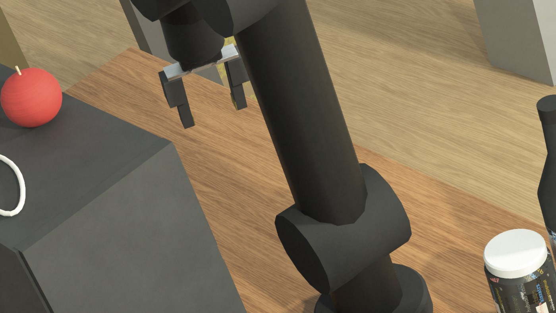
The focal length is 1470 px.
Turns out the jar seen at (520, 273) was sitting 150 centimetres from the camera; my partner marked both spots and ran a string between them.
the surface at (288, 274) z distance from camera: 183 centimetres.
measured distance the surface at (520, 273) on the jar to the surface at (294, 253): 27 centimetres.
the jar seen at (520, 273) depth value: 150 centimetres.
